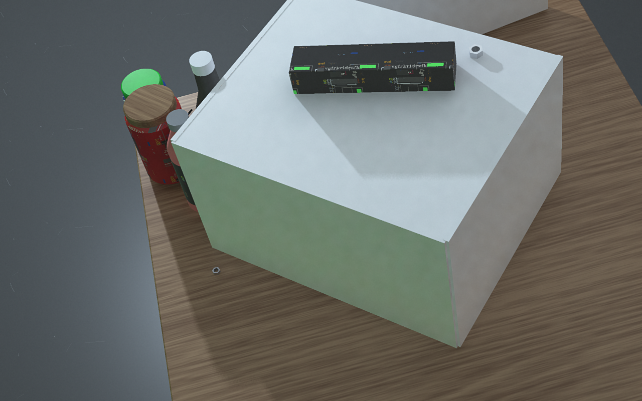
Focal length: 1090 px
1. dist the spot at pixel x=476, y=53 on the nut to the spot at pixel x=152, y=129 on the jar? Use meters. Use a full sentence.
The direct distance between the spot at pixel x=476, y=53 on the nut and the spot at pixel x=152, y=129 on the jar works out to 0.46 m.
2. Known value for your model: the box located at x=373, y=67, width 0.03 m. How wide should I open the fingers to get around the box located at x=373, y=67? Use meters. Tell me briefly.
The width of the box located at x=373, y=67 is 0.03 m.
